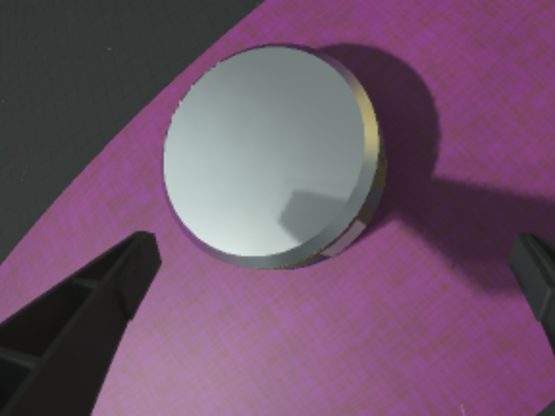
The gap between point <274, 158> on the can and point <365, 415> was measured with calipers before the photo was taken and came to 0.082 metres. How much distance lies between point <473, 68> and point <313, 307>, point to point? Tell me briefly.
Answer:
Point <473, 68> and point <313, 307> are 0.092 metres apart.
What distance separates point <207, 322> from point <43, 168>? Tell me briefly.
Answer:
Straight-line distance, point <207, 322> to point <43, 168>: 0.111 metres.
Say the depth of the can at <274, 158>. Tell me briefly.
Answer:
The can at <274, 158> has a depth from the camera of 0.115 metres.
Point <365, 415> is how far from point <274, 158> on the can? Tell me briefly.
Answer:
Measured point to point, point <274, 158> on the can and point <365, 415> are 0.082 metres apart.
